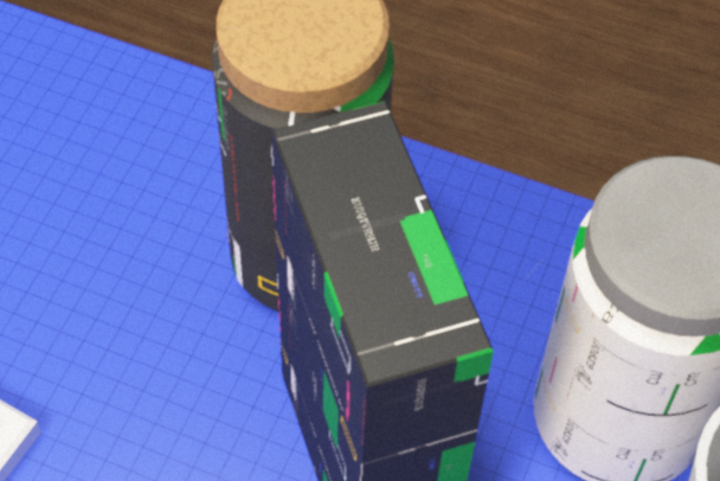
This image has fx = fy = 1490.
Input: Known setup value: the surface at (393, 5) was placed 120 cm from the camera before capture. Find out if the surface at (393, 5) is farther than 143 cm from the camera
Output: Nope
